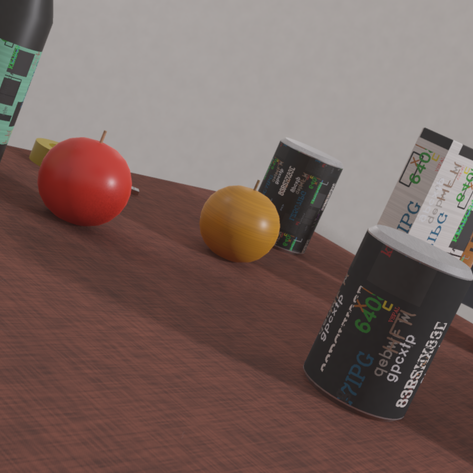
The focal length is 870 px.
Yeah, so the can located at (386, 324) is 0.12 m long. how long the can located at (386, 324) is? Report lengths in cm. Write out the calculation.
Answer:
Physical size = 12.0 cm (as stated)
There's nothing to calculate: the length is 12.0 cm.
